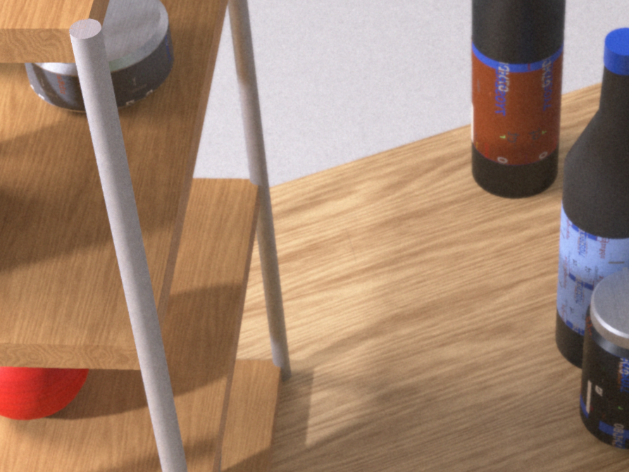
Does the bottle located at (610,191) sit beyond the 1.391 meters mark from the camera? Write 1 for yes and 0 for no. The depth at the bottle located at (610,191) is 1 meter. 0
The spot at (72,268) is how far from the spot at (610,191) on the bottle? 0.388 meters
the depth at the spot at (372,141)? 2.145 meters
